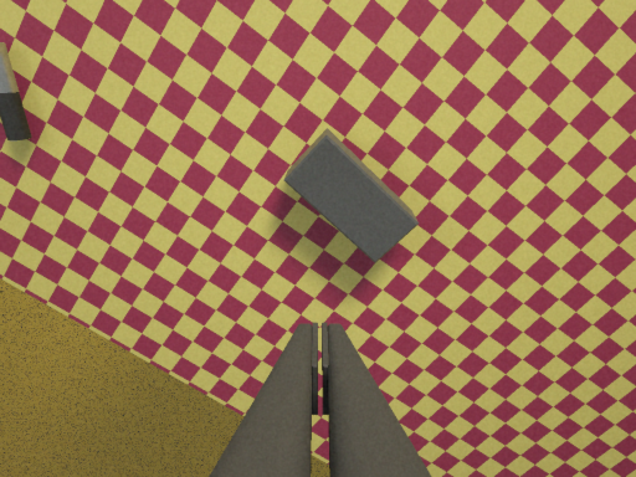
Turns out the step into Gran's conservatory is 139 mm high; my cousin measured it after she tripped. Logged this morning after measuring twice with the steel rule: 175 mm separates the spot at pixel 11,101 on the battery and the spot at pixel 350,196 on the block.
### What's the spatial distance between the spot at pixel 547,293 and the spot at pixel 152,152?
239 mm

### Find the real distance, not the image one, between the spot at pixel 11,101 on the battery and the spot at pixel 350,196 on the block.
175 mm

